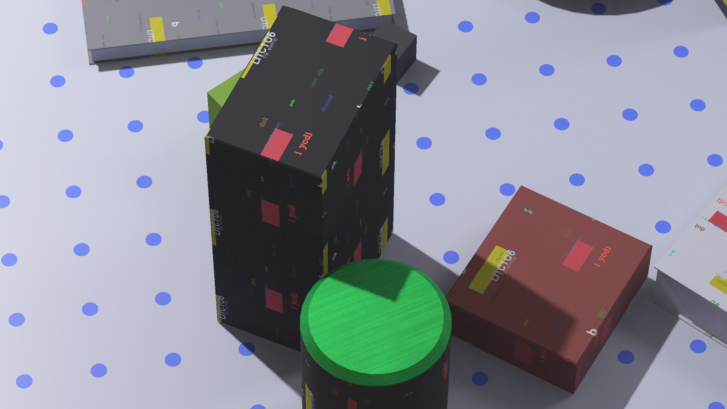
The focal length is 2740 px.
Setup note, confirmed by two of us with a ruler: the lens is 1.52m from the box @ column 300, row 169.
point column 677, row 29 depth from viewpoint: 1.82m.
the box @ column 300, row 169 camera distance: 1.52m.
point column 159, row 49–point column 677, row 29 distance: 0.34m.
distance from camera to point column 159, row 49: 1.8m.
